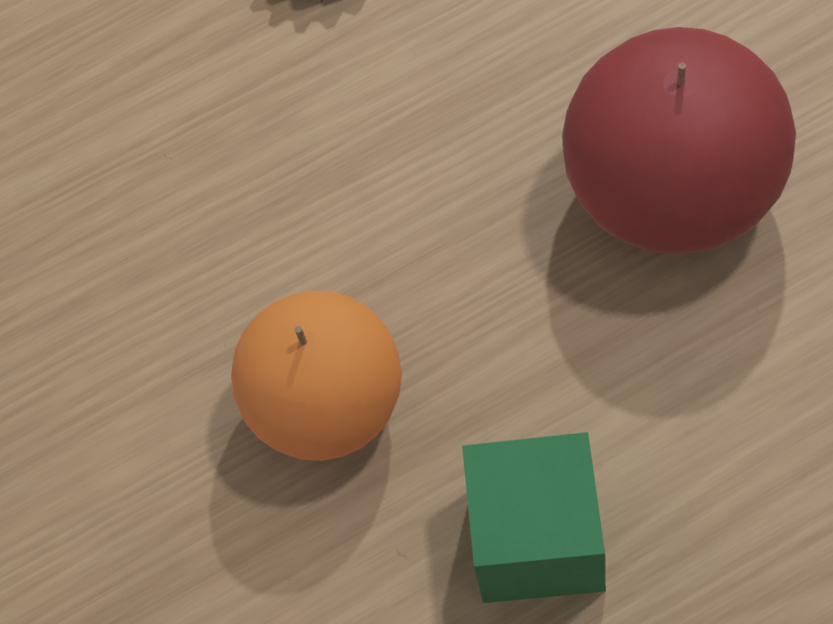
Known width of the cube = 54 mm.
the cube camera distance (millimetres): 684
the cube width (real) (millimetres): 54
